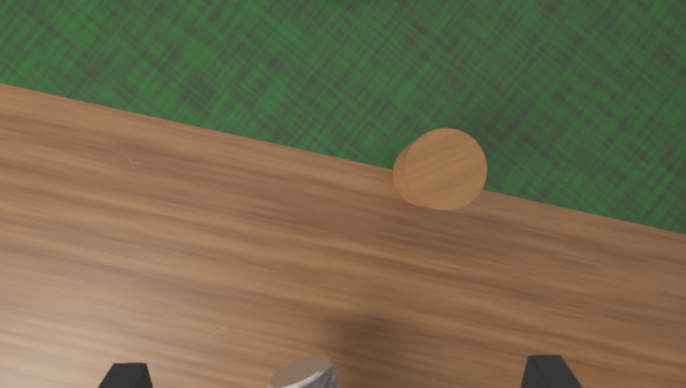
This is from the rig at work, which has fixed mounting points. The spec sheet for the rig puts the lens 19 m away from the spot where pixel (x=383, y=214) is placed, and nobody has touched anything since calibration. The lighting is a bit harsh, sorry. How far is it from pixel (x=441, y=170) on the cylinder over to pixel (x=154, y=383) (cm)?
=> 15.1 cm
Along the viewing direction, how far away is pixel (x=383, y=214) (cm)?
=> I think there's been a mix-up: it looks like 19.3 cm, not 19 m.
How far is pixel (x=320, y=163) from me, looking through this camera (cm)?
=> 19.2 cm
